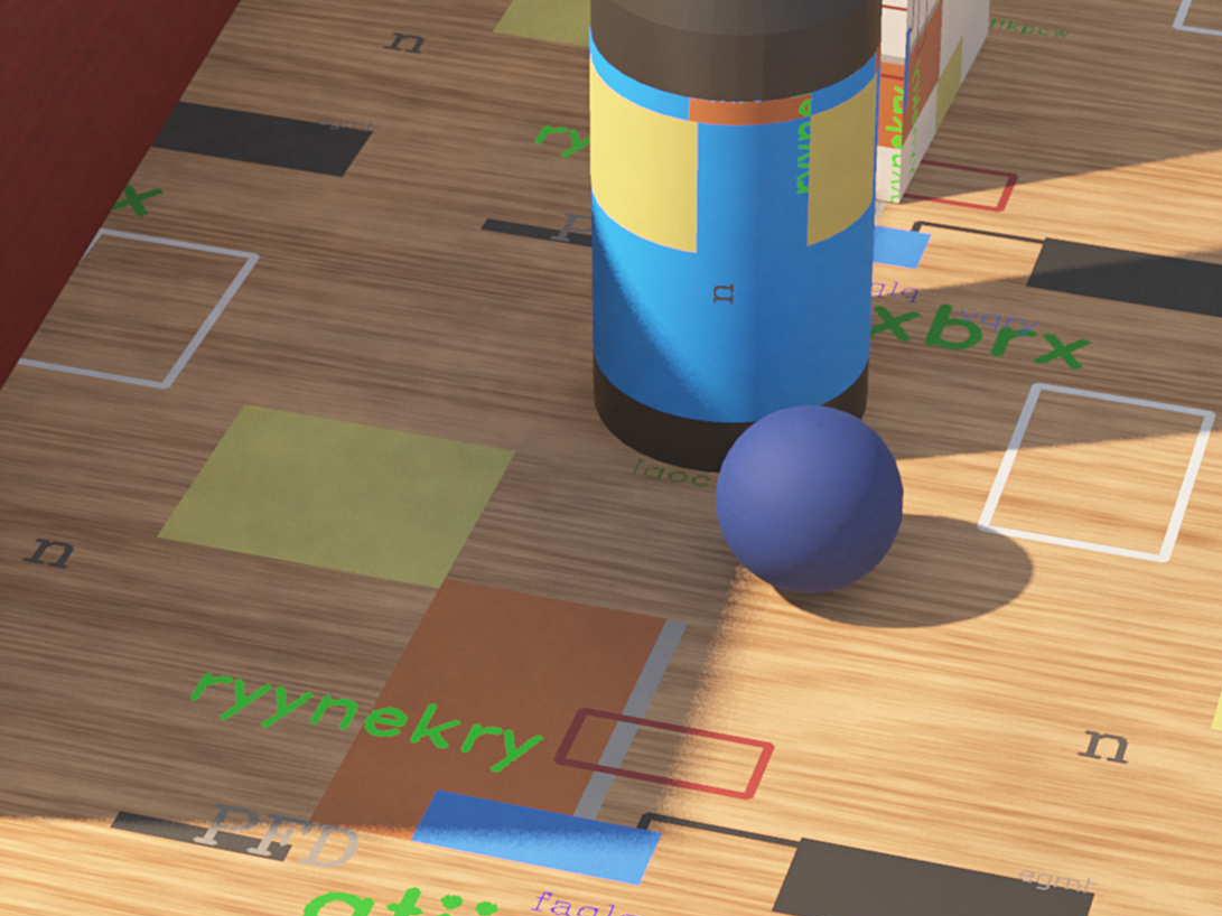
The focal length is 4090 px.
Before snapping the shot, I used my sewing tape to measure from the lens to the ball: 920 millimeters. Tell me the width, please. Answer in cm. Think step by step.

Depth ≈ 92.0 cm (given)
Endpoints: (716, 499), (903, 499)
Apparent span = 903 − 716 = 187 px
True span = depth × apparent span ÷ focal length = 92.0 × 187 ÷ 4090 = 4.2 cm
